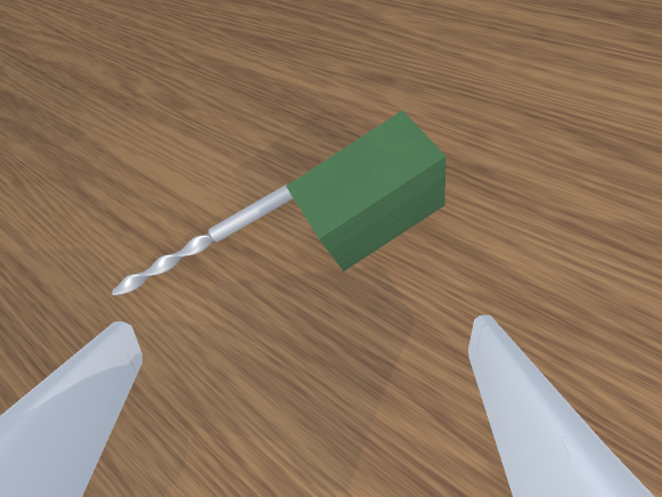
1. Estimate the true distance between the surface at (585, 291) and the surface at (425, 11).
Roughly 14.1 centimetres
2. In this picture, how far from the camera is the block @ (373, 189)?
Roughly 11.1 centimetres
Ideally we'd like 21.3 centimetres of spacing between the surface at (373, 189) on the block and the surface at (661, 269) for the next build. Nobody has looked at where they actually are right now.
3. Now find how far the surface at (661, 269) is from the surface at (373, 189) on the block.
Roughly 9.1 centimetres
